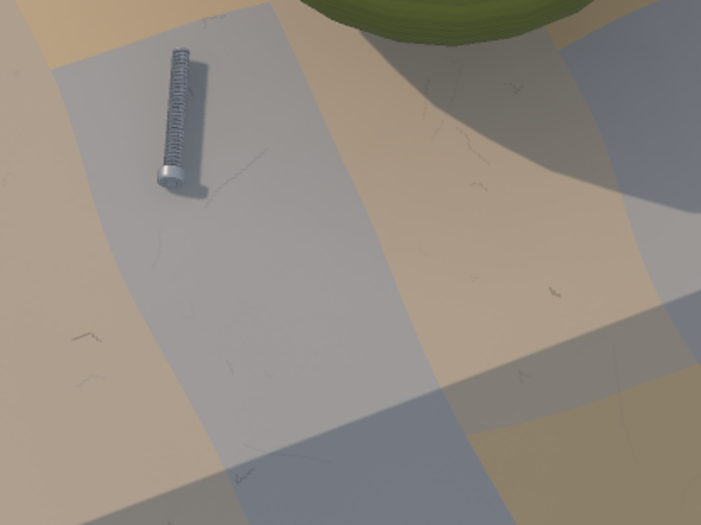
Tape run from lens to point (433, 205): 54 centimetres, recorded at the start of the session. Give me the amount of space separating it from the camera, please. 54 centimetres
